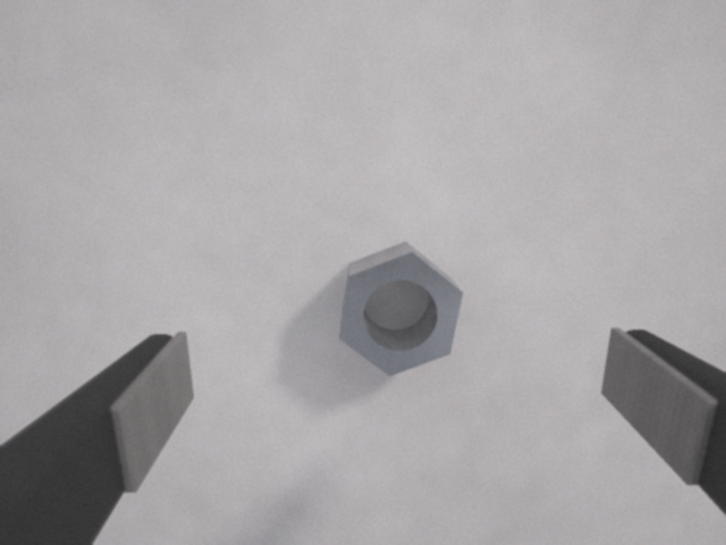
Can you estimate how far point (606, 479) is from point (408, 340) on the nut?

110 millimeters.

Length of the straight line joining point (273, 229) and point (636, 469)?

178 millimeters.

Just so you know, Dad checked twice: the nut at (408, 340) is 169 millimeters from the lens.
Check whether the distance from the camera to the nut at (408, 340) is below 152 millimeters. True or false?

False.

